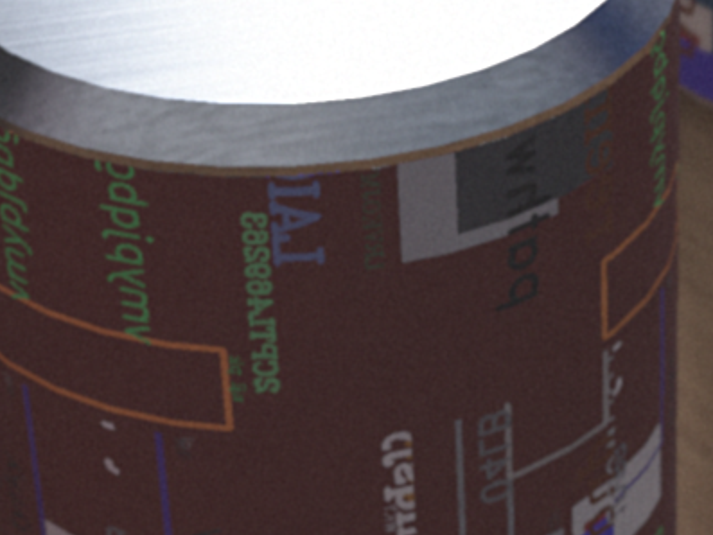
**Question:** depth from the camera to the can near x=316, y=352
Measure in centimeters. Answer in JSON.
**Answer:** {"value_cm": 28.2}

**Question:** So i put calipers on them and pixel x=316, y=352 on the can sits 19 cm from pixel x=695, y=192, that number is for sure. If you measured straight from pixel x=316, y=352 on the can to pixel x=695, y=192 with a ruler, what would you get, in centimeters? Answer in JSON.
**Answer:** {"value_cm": 19}

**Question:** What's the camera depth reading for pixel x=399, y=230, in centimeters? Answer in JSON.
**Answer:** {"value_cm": 27.1}

